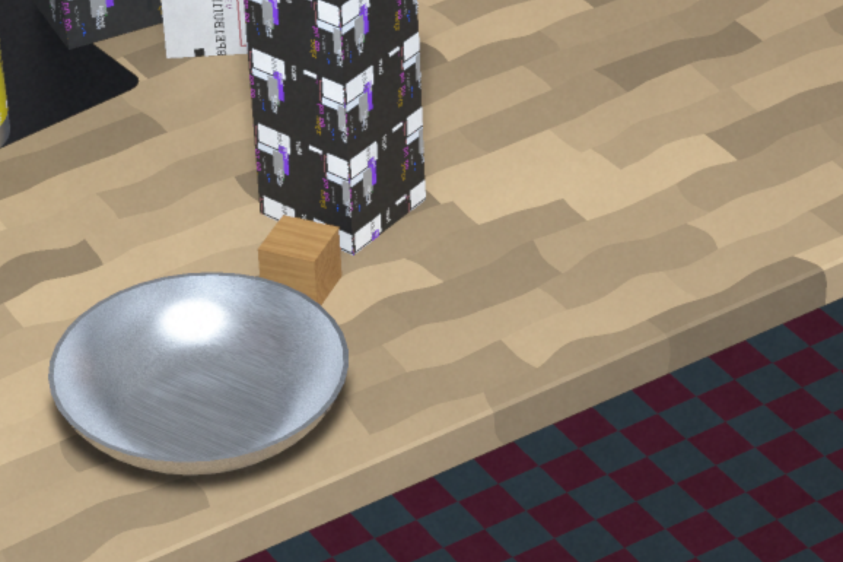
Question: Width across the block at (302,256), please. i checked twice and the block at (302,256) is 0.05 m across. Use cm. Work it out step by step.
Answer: True size ≈ 5.0 cm (given)
So the width is 5.0 cm.
